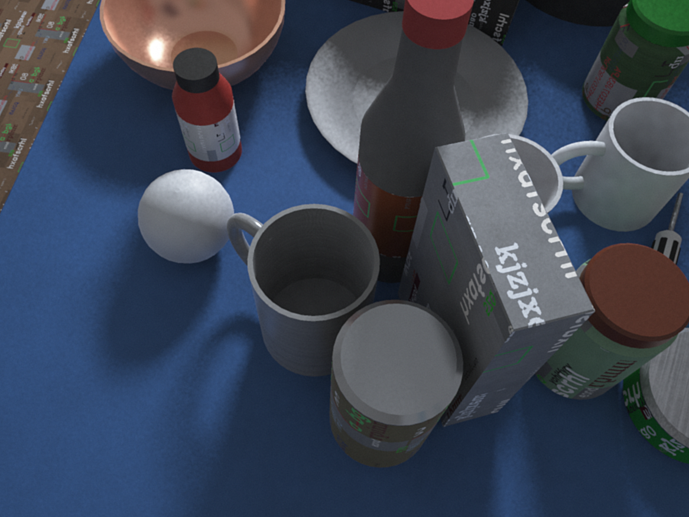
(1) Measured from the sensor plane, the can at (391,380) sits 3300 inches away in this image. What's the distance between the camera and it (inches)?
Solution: About 12.2 inches, going by the photo. Is 3300 inches a typo?
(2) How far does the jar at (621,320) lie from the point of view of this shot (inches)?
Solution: 13.4 inches.
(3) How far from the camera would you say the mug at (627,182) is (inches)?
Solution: 17.8 inches.
